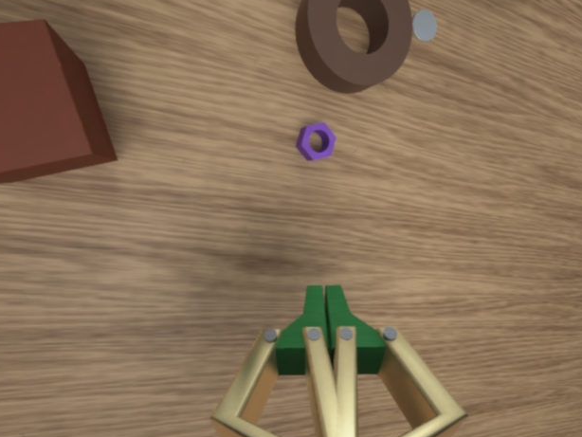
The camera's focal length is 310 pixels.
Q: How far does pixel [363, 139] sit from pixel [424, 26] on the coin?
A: 0.082 meters.
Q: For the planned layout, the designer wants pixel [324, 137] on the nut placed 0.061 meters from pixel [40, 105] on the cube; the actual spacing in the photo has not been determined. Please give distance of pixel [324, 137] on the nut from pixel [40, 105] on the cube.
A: 0.13 meters.
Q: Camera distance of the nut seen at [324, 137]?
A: 0.182 meters.
